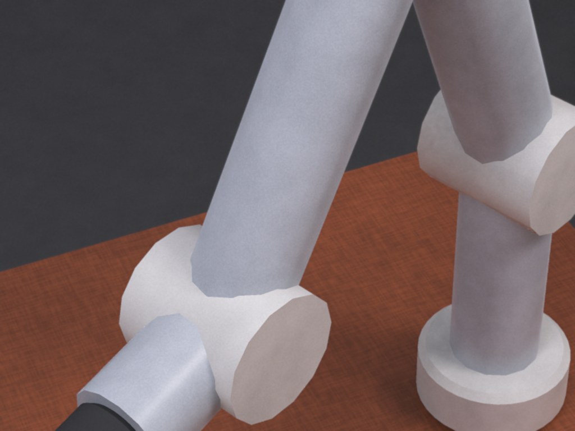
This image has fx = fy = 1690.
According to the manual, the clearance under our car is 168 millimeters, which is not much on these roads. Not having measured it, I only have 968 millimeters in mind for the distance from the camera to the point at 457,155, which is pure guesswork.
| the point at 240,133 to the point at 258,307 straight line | 73 millimeters |
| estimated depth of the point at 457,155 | 817 millimeters |
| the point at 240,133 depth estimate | 699 millimeters |
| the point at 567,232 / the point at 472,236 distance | 209 millimeters |
